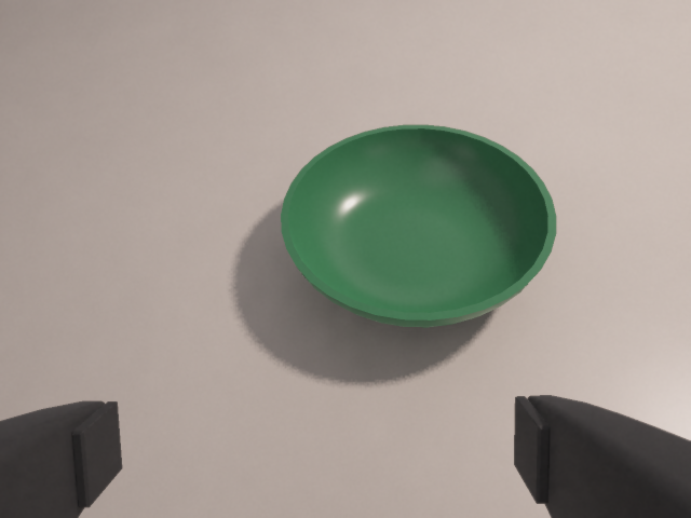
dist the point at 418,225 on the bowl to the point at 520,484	4.4 in
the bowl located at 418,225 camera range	9.5 in
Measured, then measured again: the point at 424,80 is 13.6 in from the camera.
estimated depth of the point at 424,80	13.6 in
